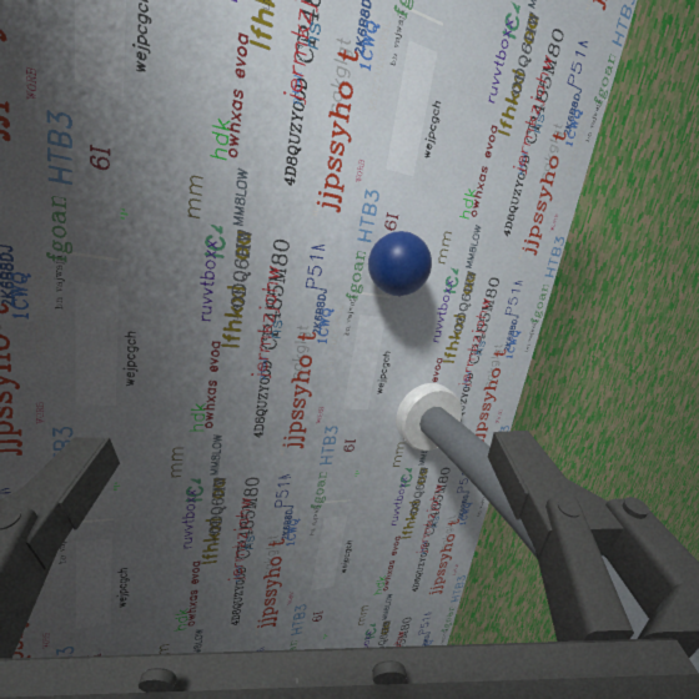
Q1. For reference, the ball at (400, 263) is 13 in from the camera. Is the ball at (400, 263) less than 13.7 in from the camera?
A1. Yep

